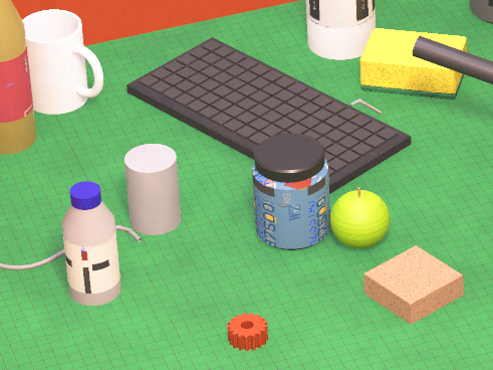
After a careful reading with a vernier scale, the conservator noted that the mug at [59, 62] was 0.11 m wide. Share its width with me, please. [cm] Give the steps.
Actual span = 11.0 cm (given)
No estimate is needed, so the answer is 11.0 cm.
